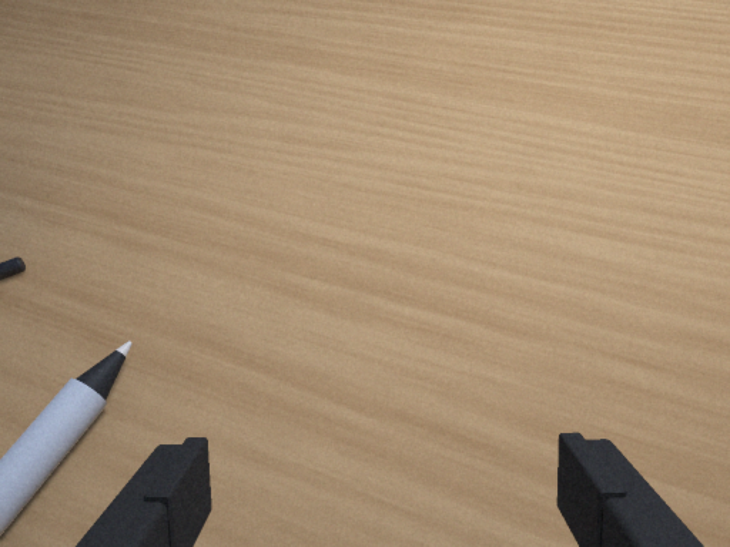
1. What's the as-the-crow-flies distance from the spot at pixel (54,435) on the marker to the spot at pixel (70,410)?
Around 1 centimeter, point to point.
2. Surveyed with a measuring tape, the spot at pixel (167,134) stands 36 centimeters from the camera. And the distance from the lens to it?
Depth: 36 centimeters.
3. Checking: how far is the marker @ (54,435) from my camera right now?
The depth is 23.2 centimeters.
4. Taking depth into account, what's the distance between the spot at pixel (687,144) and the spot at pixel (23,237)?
32.7 centimeters
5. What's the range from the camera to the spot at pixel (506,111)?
34 centimeters from the camera.
